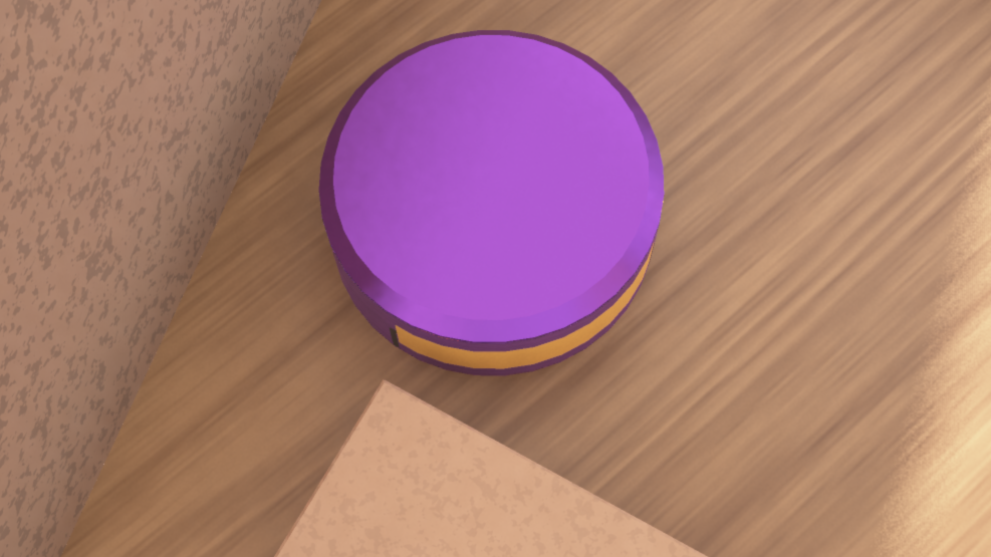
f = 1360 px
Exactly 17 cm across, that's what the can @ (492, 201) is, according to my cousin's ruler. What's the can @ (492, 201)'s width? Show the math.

Actual size ≈ 17.0 cm (as stated)
There's nothing to calculate: the width is 17.0 cm.
